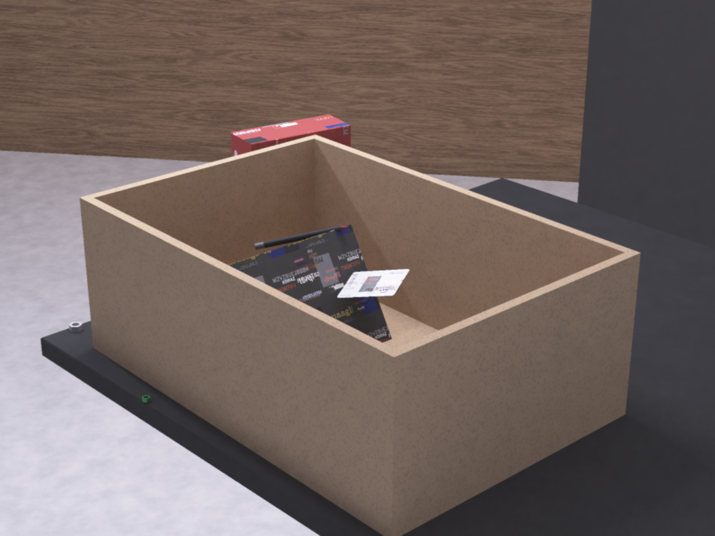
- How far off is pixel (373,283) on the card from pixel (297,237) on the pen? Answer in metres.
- 0.12 m
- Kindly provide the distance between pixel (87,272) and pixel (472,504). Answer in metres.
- 0.63 m
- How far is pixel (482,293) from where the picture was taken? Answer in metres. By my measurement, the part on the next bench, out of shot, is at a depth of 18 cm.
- 1.76 m
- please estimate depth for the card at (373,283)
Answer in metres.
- 1.69 m
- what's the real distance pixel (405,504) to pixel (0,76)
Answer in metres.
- 3.93 m
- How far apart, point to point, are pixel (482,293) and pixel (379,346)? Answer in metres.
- 0.45 m
